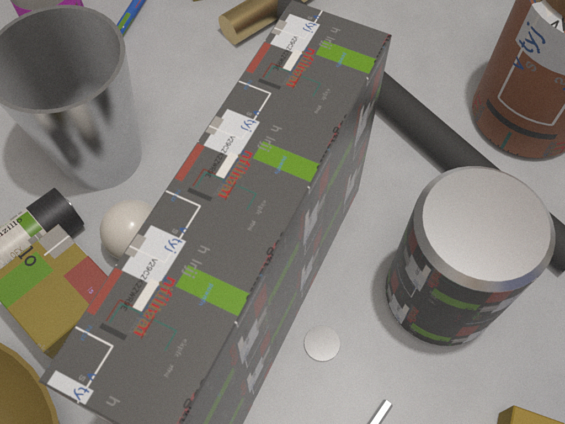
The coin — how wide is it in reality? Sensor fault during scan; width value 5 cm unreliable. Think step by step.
Depth ~ 39.4 cm
Endpoints: (309, 330), (335, 356)
Apparent size = sqrt((335 - 309)**2 + (356 - 330)**2) = 37 px
Focal length ~ 600 px
True size = depth * apparent size / focal length = 39.4 * 37 / 600 = 2.4 cm
